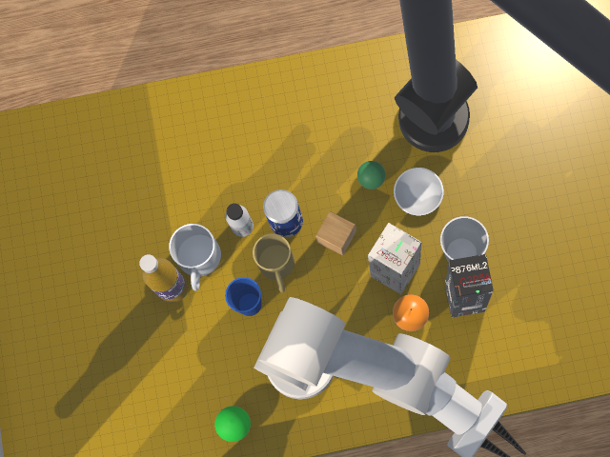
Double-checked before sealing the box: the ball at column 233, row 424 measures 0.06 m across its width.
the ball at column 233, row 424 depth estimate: 2.02 m
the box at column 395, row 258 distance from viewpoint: 1.97 m
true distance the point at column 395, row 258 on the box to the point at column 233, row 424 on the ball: 0.41 m
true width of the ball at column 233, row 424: 0.06 m
